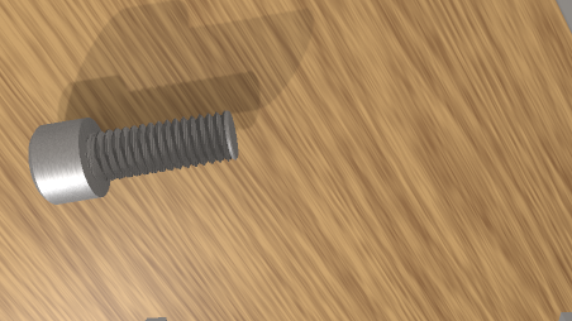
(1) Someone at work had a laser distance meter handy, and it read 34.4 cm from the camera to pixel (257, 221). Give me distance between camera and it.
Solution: It's 34.4 cm, as stated.
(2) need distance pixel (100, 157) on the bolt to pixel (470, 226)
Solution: I get 20.1 cm.
